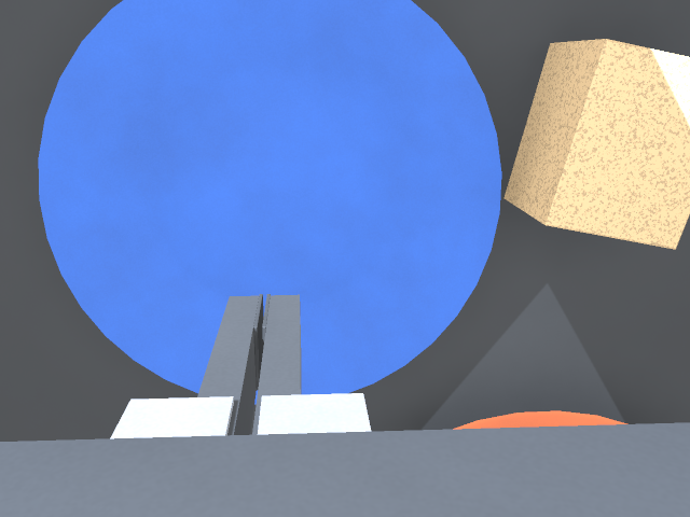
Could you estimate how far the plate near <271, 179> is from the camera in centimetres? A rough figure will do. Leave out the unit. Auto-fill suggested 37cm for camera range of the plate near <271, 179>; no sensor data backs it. 28
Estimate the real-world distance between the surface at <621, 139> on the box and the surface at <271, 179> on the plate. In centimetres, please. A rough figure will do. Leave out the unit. 15
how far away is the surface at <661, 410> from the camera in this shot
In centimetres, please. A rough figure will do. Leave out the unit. 34
